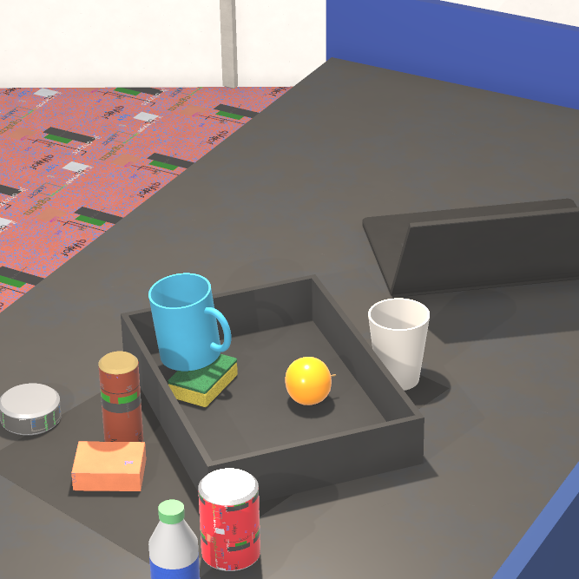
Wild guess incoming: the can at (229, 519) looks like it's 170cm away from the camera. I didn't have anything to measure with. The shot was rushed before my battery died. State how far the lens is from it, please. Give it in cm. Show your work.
Actual size ≈ 12.6 cm
Edge pixels: (227, 469), (232, 570)
Apparent size = √((232 - 227)² + (570 - 469)²) = 101 px
Focal length ≈ 1930 px
Distance from the camera = focal length × actual size / apparent size = 1930 × 12.6 / 101 = 240.8 cm
